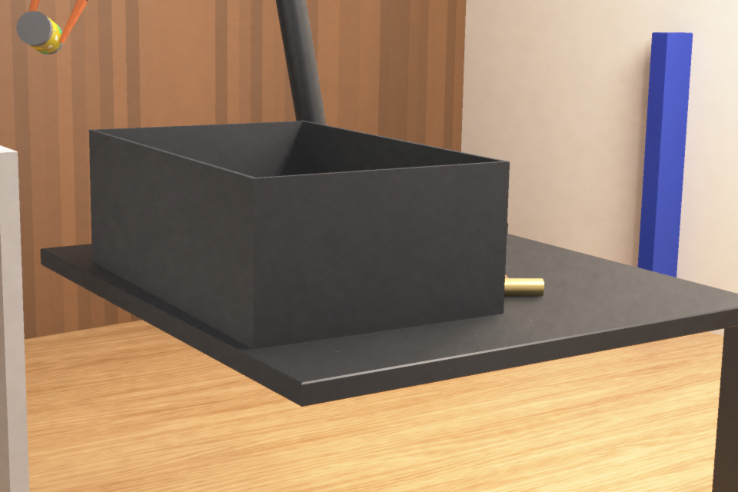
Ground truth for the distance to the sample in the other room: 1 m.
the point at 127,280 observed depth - 2.01 m
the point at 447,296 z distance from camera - 1.79 m
